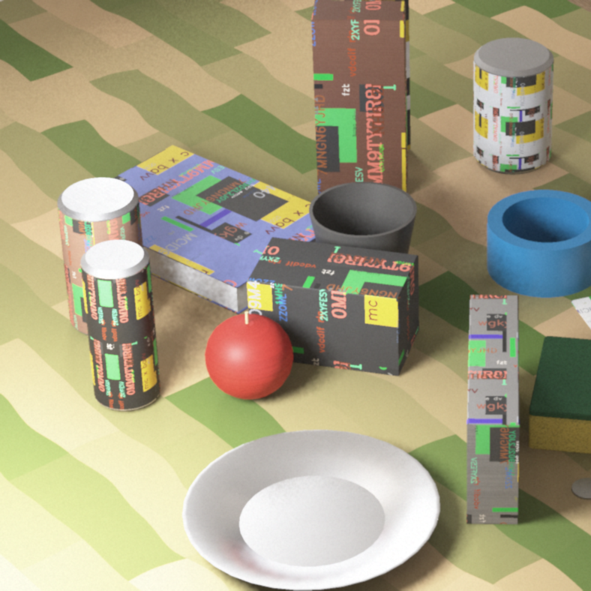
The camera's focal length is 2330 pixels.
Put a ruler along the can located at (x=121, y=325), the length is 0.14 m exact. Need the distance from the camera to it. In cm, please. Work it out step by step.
True span: about 14.0 cm (given)
Edges: (112, 240), (129, 410)
Span in the image = sqrt((129 - 112)^2 + (410 - 240)^2) = 171 px
Distance from the camera = focal length * true span / span in the image = 2330 * 14.0 / 171 = 190.8 cm
